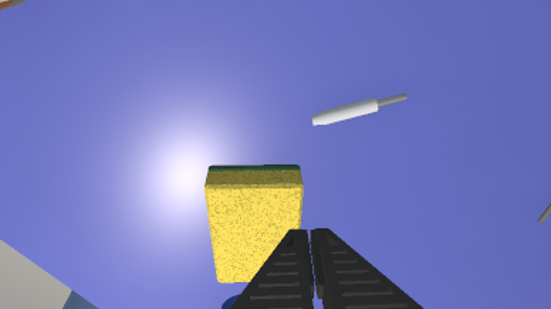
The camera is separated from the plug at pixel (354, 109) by 0.2 m.
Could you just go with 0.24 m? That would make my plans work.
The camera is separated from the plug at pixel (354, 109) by 0.2 m.
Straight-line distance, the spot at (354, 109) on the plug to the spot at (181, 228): 0.15 m.
